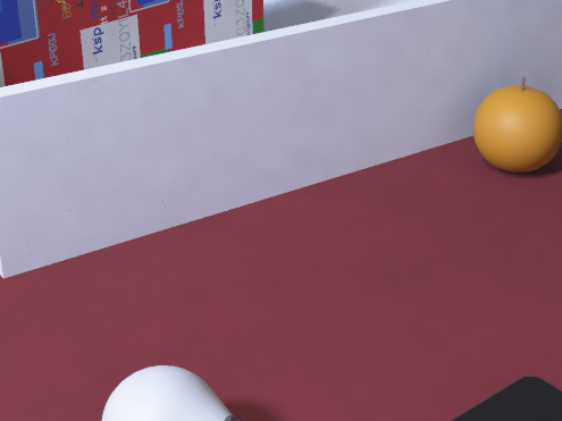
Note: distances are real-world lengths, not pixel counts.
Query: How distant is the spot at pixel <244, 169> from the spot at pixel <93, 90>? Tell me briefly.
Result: 5.3 inches or so.
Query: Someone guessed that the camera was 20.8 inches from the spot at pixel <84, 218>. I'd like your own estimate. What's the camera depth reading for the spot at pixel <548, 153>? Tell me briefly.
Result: Around 33.5 inches.
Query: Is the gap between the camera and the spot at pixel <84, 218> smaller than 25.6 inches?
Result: No
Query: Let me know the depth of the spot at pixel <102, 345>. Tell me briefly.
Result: About 27.1 inches.
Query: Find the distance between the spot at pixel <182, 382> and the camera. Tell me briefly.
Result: About 22.3 inches from the camera.
